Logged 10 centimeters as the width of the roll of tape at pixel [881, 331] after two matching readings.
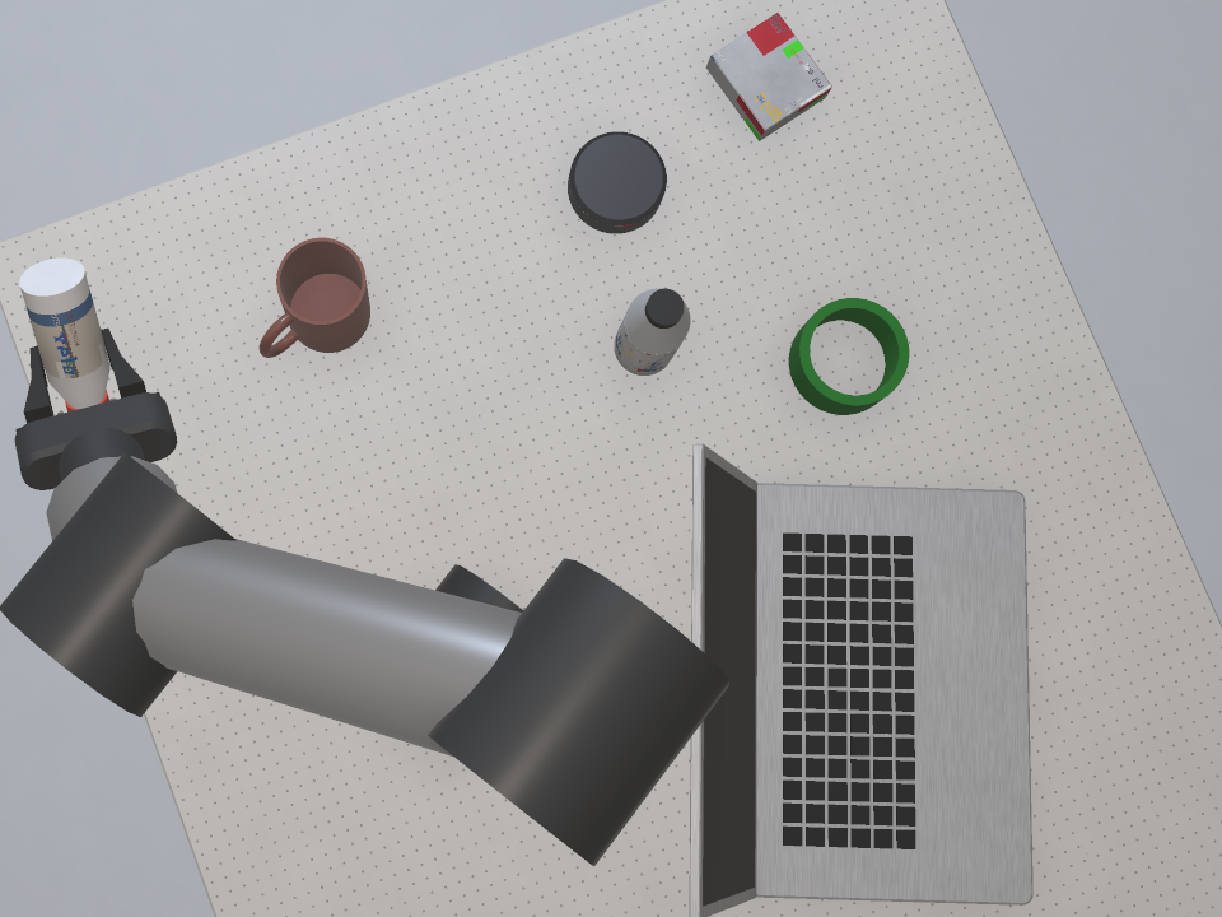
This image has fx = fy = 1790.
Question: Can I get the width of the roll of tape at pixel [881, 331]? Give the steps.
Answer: Real span = 10.0 cm (as stated)
So the width is 10.0 cm.
